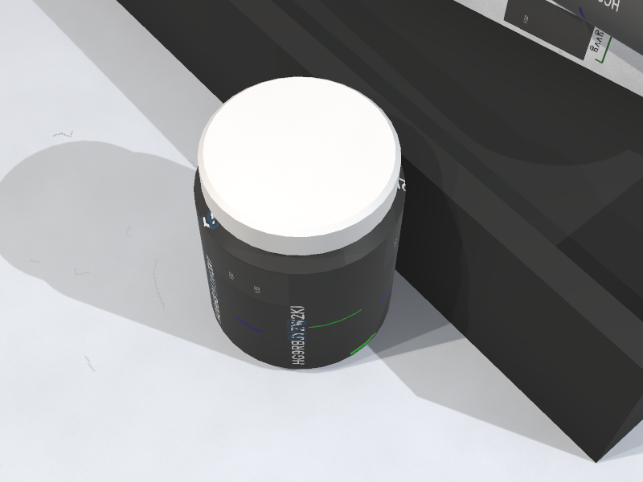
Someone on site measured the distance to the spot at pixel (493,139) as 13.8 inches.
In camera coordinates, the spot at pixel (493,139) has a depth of 13.8 inches.
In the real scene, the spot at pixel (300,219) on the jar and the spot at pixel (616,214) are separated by 5.5 inches, point to point.
